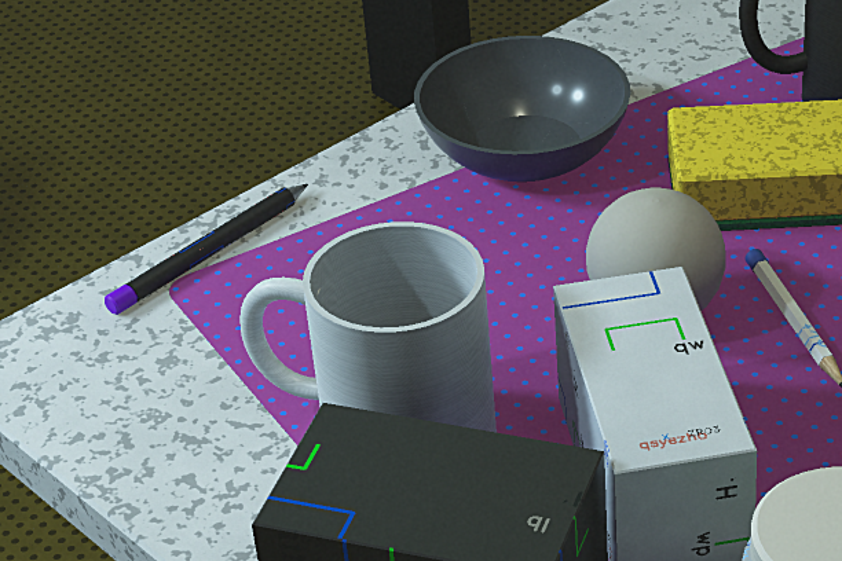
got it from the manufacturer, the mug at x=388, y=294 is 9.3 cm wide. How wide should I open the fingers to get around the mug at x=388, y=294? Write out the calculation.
Actual size ≈ 9.3 cm (given)
Answer: 9.3 cm
